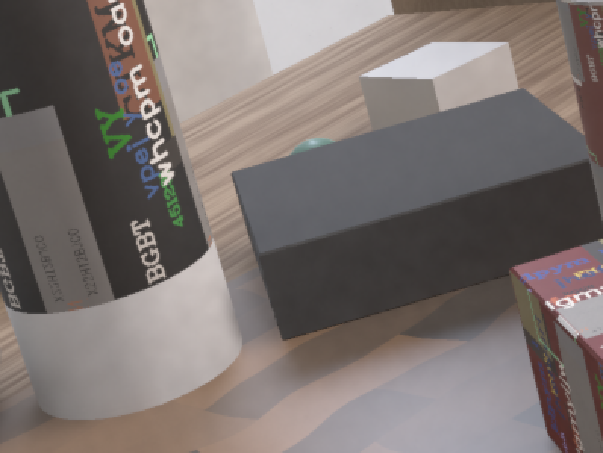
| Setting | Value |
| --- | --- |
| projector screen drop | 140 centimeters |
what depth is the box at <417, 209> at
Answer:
About 55 centimeters from the camera.
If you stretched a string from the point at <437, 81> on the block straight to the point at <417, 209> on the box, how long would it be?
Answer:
They're about 18 centimeters apart.
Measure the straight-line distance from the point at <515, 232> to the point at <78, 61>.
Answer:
About 17 centimeters apart.
